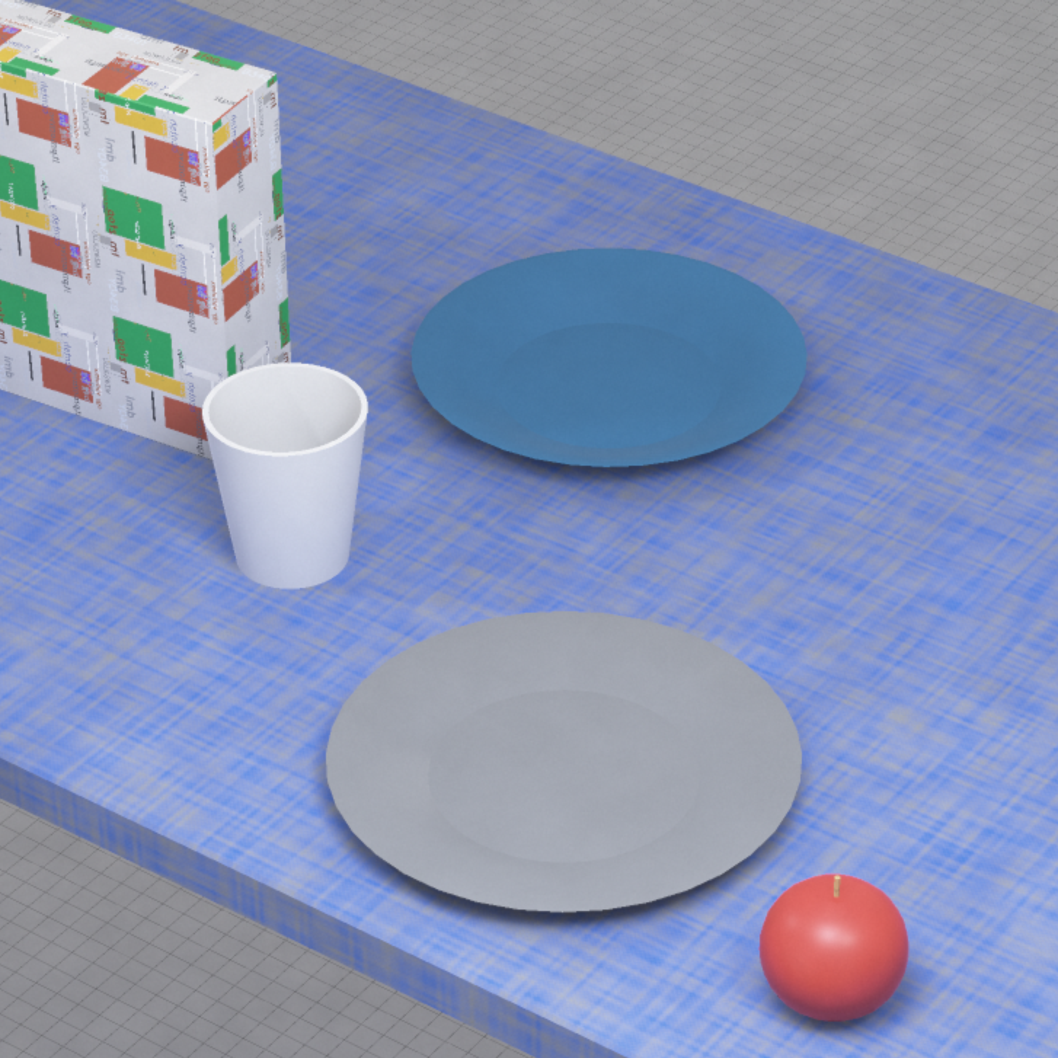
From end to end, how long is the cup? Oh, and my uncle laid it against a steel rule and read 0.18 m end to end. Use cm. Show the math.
Physical span ≈ 18.0 cm, as given
Answer: 18.0 cm
